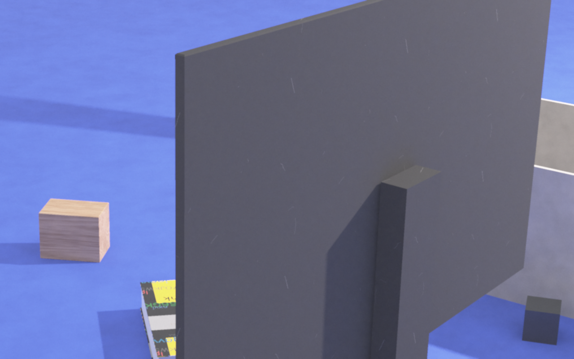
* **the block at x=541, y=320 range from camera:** 1.36 m
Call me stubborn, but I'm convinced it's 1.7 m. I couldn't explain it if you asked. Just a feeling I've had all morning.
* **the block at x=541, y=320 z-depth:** 1.36 m
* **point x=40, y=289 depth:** 1.46 m
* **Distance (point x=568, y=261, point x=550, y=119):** 0.3 m
